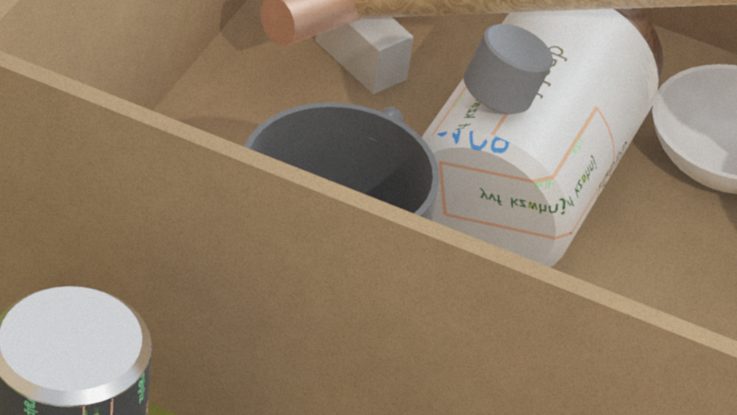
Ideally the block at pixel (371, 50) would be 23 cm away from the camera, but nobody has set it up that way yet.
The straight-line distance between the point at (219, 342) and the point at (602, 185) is 23 cm.
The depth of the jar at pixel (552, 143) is 113.3 cm.
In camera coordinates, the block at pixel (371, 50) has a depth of 125.8 cm.
